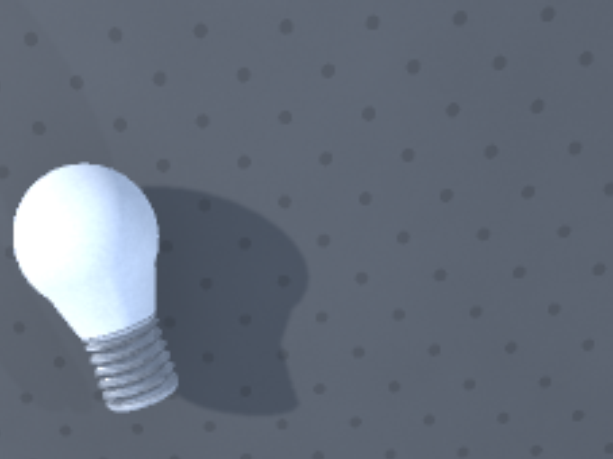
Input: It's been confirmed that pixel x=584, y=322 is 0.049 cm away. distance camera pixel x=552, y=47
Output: around 12 cm
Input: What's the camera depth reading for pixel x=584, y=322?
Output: That 0.049 cm doesn't fit this picture. I'd estimate 12.7 cm.
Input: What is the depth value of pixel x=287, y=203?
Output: around 11.3 cm
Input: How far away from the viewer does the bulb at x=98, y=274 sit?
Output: around 8.4 cm
